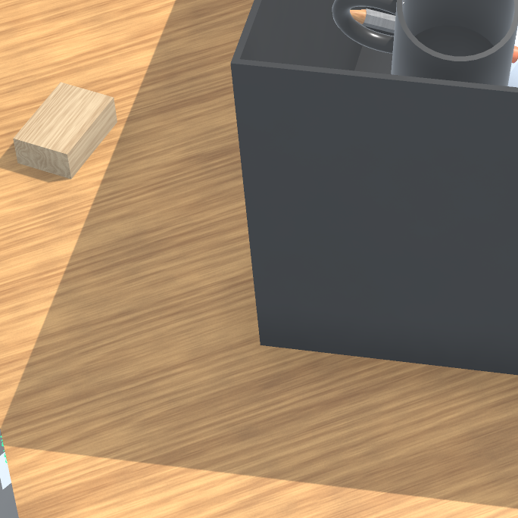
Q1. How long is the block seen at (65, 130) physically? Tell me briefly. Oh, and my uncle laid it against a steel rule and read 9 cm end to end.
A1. No need to estimate: it's 9 cm.

